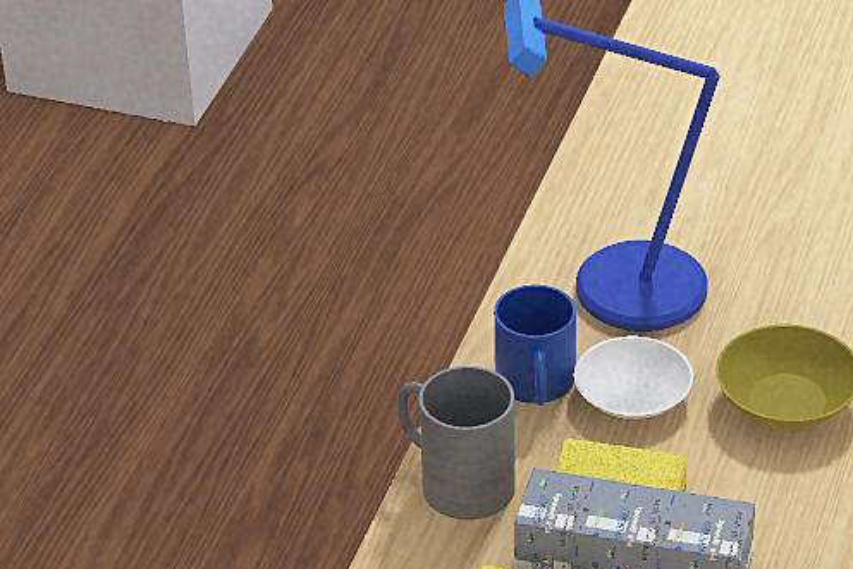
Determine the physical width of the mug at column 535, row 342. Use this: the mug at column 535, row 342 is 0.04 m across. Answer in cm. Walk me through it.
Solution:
Physical span ≈ 4.0 cm (as stated)
There's nothing to calculate: the width is 4.0 cm.
